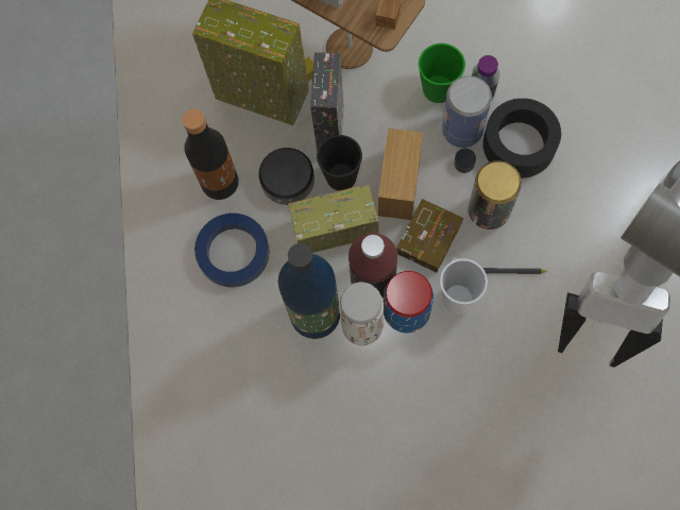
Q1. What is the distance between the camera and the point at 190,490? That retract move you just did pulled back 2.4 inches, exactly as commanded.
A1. 54 inches

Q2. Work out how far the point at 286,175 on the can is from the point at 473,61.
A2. 14.4 inches

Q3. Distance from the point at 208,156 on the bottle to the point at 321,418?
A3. 16.2 inches

